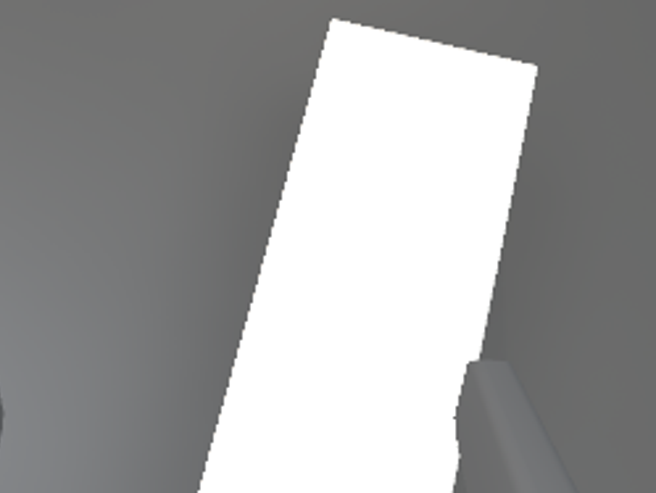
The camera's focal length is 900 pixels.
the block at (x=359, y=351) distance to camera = 21 cm
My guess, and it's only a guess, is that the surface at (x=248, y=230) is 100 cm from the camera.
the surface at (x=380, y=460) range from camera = 20 cm
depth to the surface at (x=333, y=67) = 23 cm
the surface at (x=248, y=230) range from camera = 25 cm
